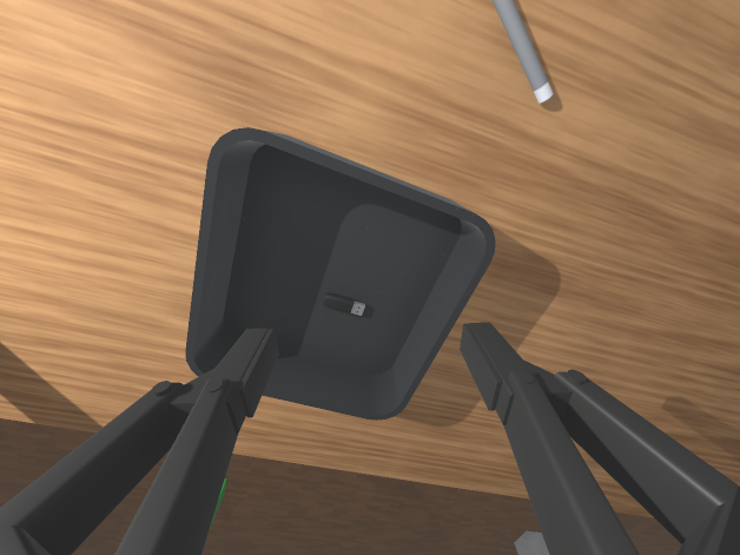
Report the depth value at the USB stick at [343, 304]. 10.5 inches
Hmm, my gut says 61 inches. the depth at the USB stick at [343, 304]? 10.5 inches
